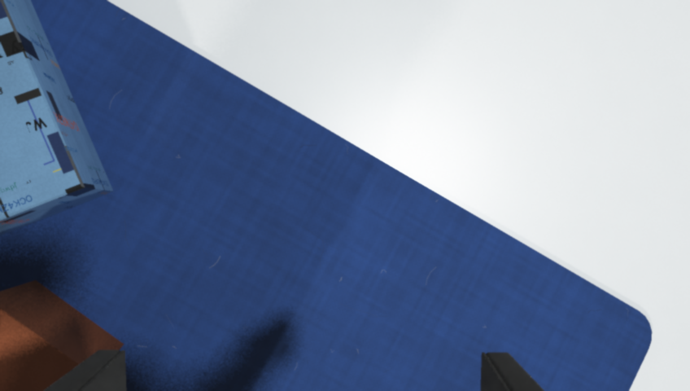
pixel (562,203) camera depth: 305 mm.
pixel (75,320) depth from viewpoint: 249 mm.
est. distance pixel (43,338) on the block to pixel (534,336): 235 mm.
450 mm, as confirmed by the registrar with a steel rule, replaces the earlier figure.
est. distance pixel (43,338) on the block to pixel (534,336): 450 mm.
